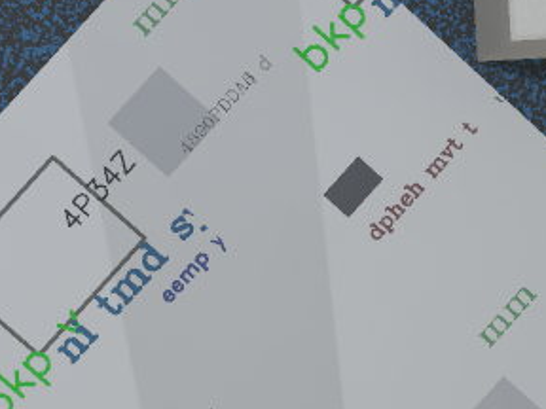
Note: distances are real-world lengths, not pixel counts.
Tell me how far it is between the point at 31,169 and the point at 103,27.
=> I'd say 52 millimeters.
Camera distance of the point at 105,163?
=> I'd say 398 millimeters.
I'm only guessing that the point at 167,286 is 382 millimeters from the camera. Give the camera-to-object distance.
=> The point at 167,286 sits about 398 millimeters away.
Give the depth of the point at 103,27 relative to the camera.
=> I'd estimate 397 millimeters.
